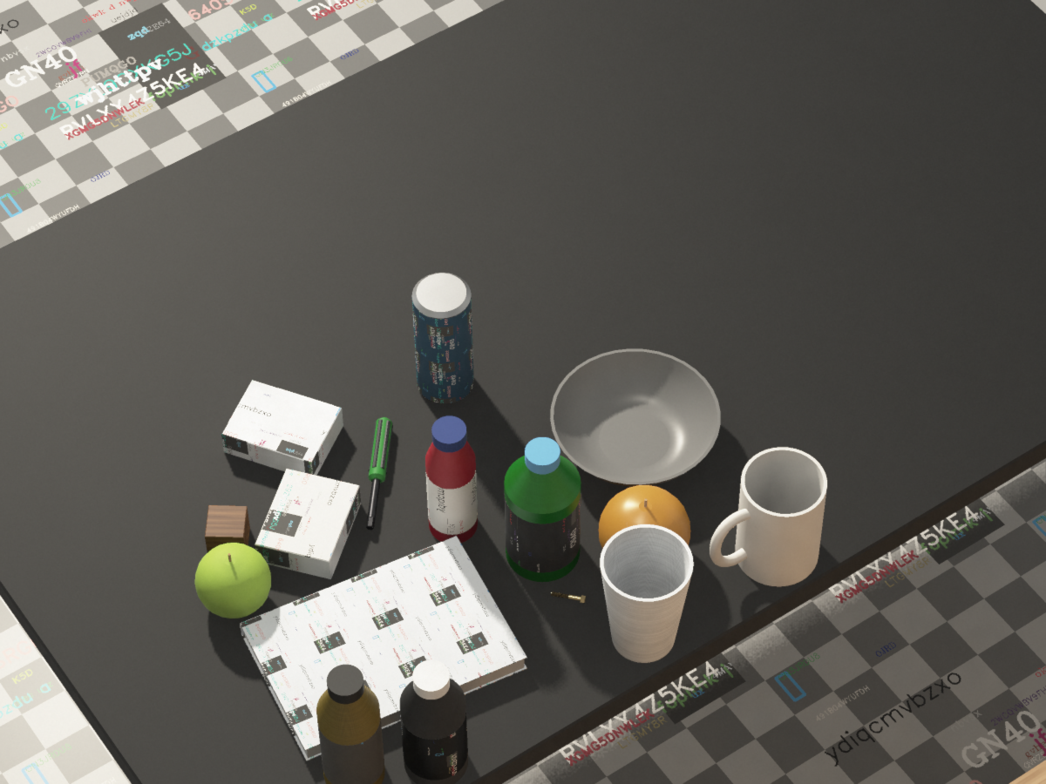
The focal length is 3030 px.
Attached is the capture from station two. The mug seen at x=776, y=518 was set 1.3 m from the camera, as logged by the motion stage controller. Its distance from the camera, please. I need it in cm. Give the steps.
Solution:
Distance ≈ 130.0 cm (from the question)
There's nothing to calculate: the depth is 130.0 cm.
